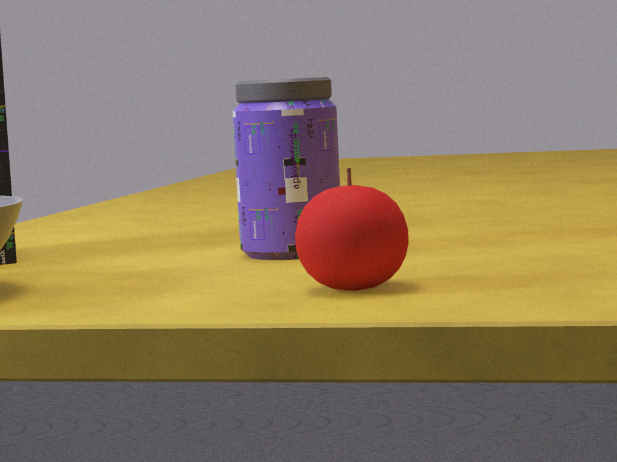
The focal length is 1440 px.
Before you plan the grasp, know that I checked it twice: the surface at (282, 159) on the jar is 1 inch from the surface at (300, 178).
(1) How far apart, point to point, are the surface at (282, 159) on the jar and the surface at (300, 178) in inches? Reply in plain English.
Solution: I get 1 inch.
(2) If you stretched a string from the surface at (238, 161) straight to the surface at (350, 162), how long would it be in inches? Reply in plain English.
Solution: It comes to 58 inches.
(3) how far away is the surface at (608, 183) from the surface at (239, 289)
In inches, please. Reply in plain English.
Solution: Straight line: 38.6 inches.
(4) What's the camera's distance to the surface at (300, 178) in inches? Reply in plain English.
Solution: The depth is 52.5 inches.
